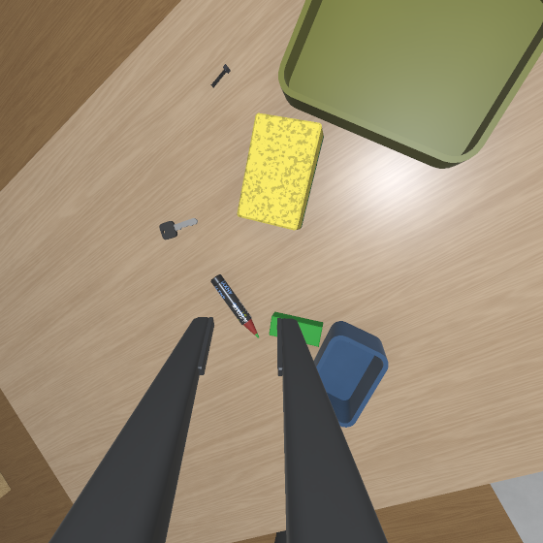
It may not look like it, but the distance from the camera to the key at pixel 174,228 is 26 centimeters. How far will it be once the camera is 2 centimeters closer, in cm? 24 centimeters
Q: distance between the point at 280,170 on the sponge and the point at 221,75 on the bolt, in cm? 10 centimeters
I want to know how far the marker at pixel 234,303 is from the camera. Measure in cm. 24.9 centimeters
